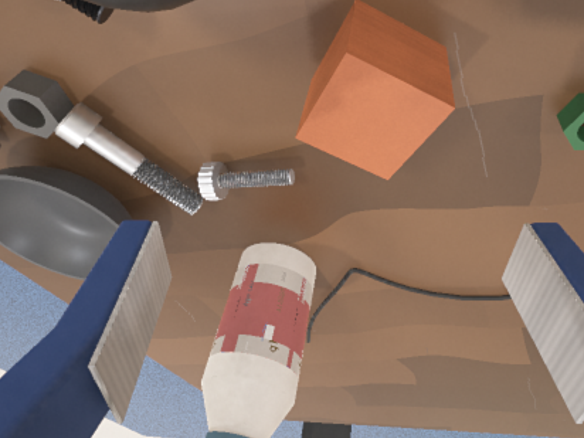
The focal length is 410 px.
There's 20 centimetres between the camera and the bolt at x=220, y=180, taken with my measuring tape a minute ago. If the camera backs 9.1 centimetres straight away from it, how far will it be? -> 29.1 centimetres
